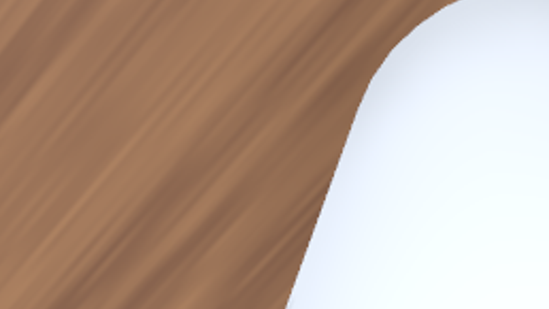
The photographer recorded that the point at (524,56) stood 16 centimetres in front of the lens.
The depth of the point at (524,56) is 16 centimetres.
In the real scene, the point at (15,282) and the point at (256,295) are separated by 4.5 centimetres, point to point.
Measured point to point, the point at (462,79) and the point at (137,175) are 8.2 centimetres apart.
